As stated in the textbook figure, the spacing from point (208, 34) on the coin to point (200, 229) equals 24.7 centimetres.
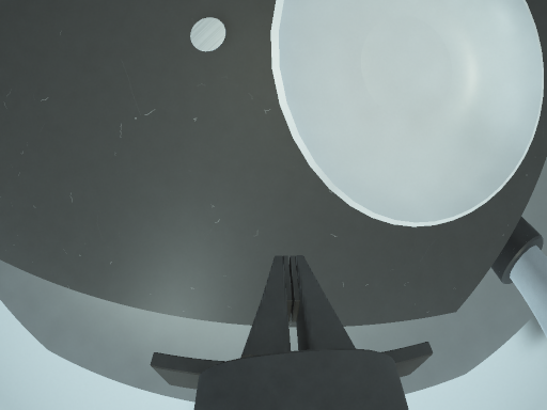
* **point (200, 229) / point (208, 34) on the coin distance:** 24.7 centimetres
